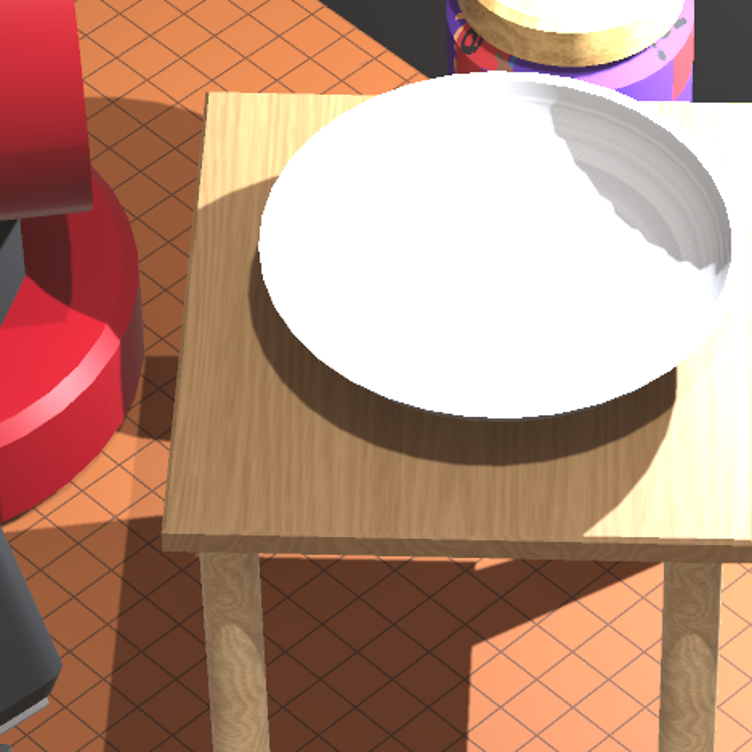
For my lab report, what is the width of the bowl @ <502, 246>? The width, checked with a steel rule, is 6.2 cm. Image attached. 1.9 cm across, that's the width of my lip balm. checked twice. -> 6.2 cm.
